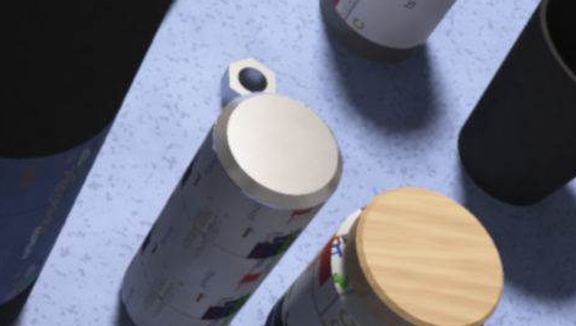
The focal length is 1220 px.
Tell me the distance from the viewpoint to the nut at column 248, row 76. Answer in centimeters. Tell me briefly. The z-distance from the camera to the nut at column 248, row 76 is 64.6 cm.
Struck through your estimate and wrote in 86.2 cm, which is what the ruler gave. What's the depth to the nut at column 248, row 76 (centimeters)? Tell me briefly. Along the camera's viewing axis, the nut at column 248, row 76 is 86.2 cm out.
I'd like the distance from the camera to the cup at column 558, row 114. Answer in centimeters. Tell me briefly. The z-distance from the camera to the cup at column 558, row 114 is 80.5 cm.
